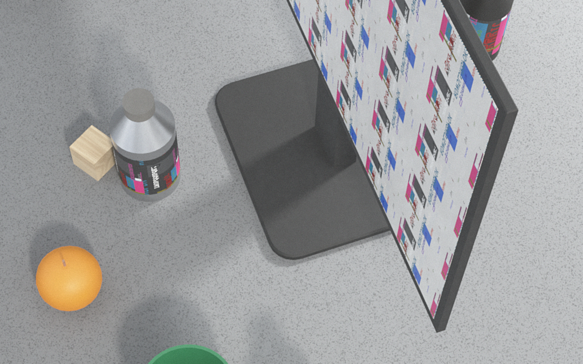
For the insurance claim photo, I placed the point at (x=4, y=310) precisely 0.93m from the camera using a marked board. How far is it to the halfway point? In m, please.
0.465m
